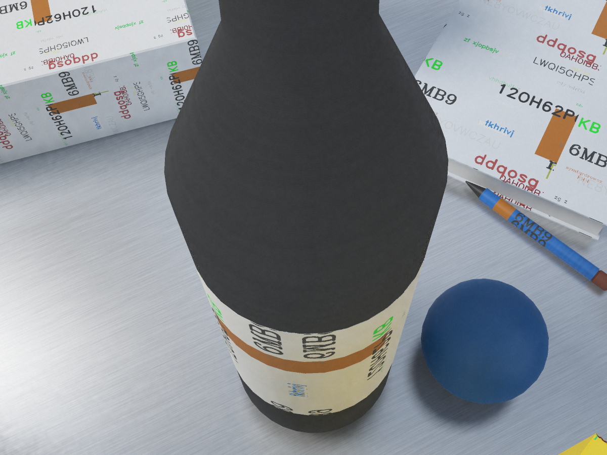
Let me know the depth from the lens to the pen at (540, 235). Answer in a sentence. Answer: I'd say 379 mm.
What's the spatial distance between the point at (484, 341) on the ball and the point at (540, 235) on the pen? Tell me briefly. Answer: Around 98 mm, point to point.
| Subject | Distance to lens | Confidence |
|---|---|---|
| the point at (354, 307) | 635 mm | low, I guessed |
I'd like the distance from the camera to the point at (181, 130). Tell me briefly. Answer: Looks like 177 mm.
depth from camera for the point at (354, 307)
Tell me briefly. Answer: Around 196 mm.
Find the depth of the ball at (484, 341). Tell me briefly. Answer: Around 305 mm.
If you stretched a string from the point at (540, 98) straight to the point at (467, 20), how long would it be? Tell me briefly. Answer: Just about 68 mm.
